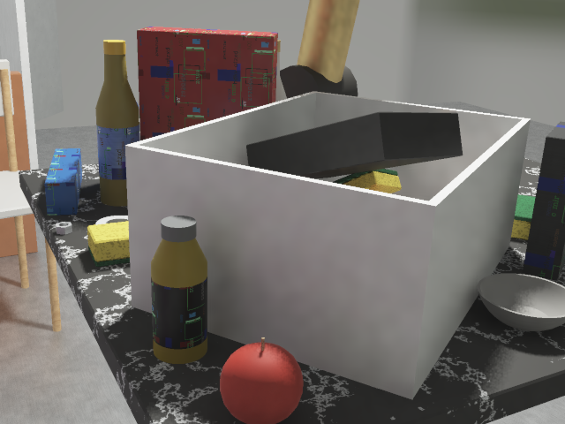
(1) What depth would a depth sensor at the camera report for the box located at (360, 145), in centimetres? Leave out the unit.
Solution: 64.6
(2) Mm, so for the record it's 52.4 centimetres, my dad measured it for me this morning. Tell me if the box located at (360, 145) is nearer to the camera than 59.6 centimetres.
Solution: yes
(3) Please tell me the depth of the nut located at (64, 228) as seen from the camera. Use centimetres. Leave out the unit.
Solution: 69.8
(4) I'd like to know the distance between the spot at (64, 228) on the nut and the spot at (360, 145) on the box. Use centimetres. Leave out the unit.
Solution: 34.4
